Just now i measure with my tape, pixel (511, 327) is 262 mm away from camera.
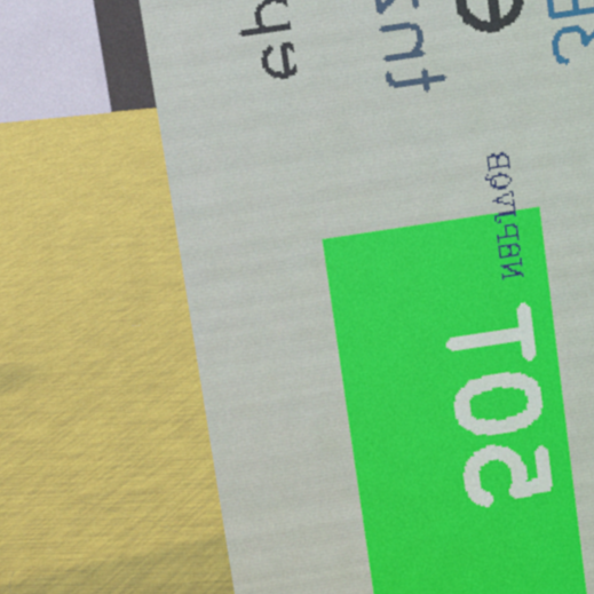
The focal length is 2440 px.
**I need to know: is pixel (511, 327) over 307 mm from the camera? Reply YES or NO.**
NO

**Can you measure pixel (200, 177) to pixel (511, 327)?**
37 mm

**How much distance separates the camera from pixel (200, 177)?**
257 mm

